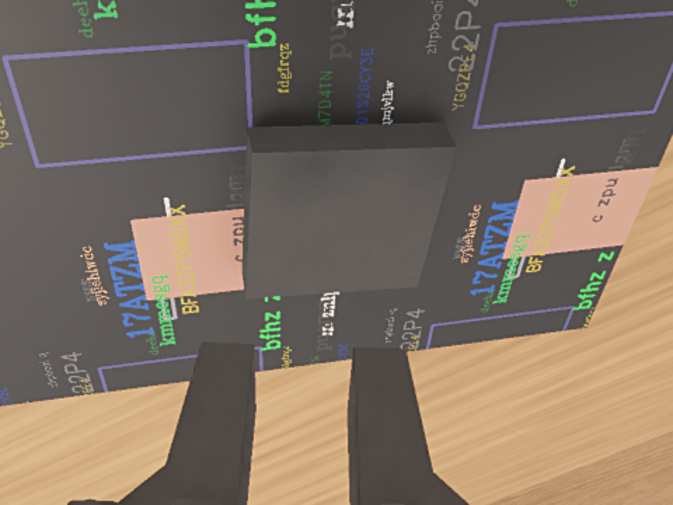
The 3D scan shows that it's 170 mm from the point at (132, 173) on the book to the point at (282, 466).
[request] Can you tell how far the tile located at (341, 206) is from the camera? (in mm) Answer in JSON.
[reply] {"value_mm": 172}
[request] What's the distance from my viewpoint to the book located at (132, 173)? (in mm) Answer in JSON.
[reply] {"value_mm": 165}
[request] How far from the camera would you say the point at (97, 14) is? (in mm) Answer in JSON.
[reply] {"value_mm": 138}
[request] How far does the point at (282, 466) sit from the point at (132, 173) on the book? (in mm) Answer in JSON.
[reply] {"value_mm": 170}
